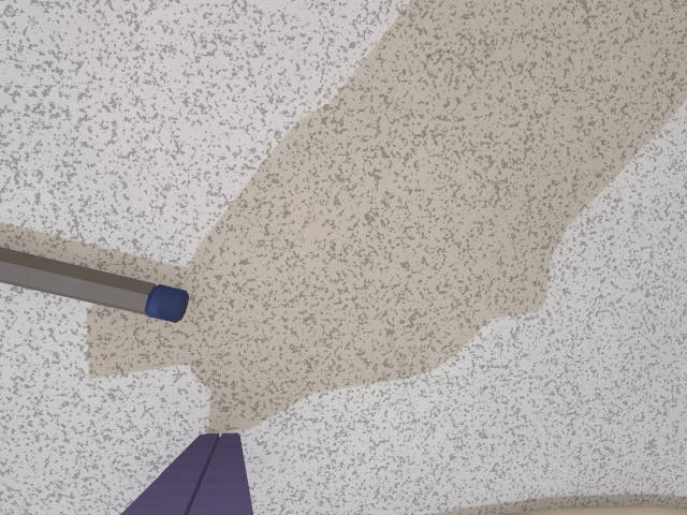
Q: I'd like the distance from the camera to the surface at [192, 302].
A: ~11.3cm.
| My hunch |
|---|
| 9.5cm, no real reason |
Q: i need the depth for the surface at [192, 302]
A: ~11.3cm.
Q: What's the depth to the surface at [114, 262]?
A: ~10.9cm.
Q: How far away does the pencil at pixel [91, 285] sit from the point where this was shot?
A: ~10.1cm.
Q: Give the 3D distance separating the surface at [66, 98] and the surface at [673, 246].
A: ~18.7cm.
